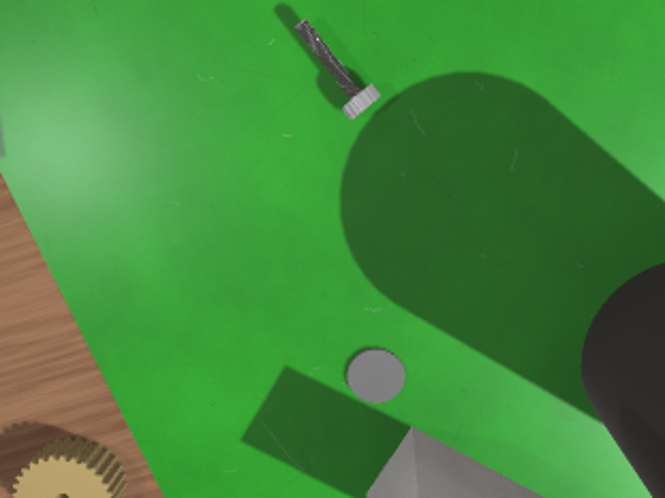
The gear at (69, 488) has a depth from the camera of 28.8 centimeters.
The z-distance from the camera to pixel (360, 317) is 27.8 centimeters.
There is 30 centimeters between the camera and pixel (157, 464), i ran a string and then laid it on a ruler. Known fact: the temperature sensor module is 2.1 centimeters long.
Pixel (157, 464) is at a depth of 30 centimeters.
